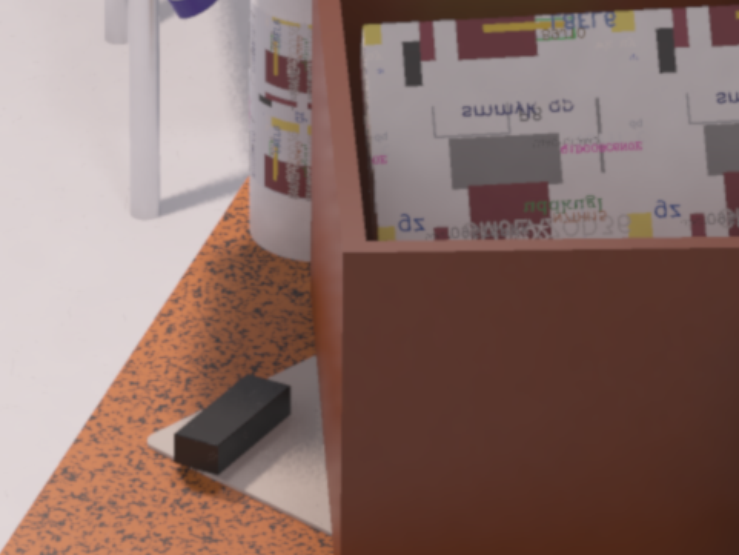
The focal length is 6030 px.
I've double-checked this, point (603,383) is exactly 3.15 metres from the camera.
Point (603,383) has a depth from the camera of 3.15 metres.
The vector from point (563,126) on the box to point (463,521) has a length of 0.22 metres.
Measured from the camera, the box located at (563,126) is 3.24 metres away.
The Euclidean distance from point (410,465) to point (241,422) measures 0.22 metres.
